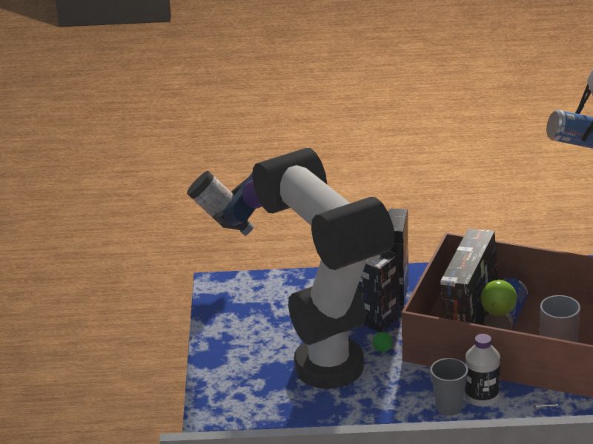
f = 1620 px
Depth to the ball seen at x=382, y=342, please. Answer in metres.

around 3.24 m

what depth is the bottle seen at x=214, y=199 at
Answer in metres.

around 3.44 m

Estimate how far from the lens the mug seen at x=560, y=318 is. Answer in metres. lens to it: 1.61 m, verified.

1.61 m

